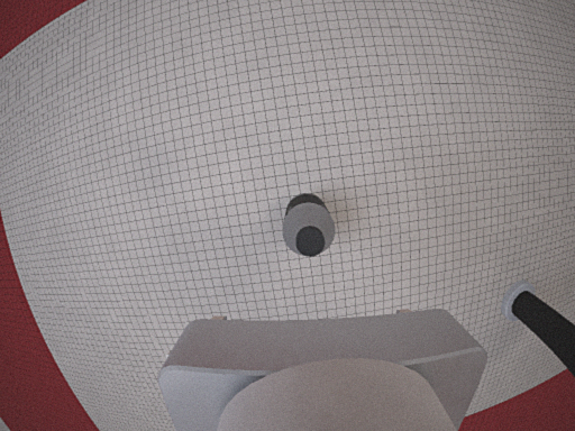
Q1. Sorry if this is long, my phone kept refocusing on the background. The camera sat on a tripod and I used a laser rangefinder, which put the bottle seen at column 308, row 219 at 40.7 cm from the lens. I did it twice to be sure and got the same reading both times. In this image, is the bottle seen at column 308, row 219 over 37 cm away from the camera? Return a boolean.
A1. True

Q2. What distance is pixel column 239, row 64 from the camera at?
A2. 51.7 cm.

